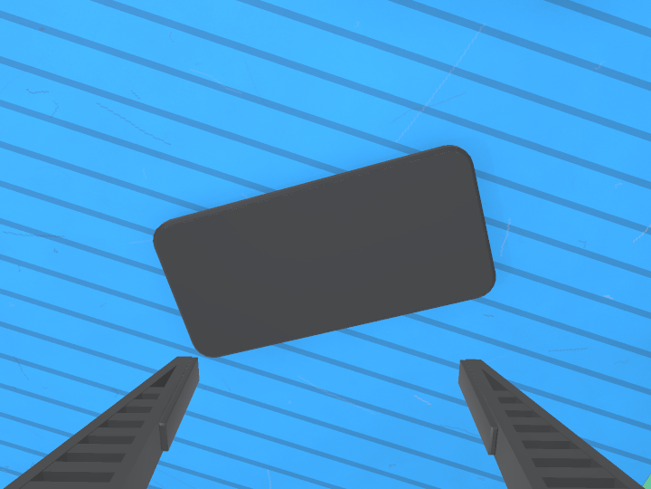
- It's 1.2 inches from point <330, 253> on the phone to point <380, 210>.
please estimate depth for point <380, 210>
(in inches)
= 9.6
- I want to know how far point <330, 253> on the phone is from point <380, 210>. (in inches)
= 1.2
